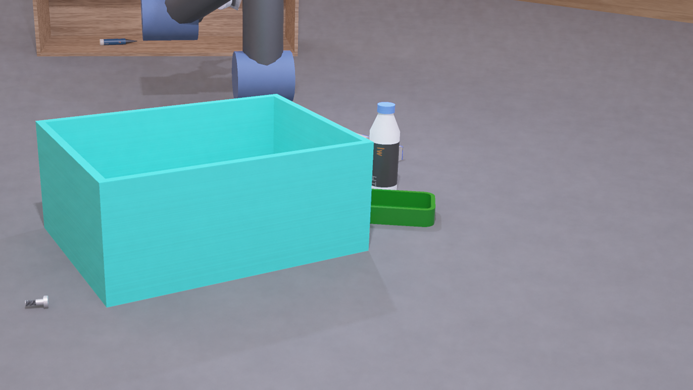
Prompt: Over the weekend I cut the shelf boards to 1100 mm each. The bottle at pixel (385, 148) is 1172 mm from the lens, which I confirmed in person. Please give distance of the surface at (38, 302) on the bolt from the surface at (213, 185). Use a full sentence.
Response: Taking depth into account, the surface at (38, 302) on the bolt and the surface at (213, 185) are 194 mm apart.

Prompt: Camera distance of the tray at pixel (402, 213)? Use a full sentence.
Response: Measured from the camera, the tray at pixel (402, 213) is 1096 mm away.

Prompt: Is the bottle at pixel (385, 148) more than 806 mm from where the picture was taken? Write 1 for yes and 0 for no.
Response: 1

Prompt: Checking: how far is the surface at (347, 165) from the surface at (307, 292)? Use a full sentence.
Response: The surface at (347, 165) and the surface at (307, 292) are 143 mm apart.

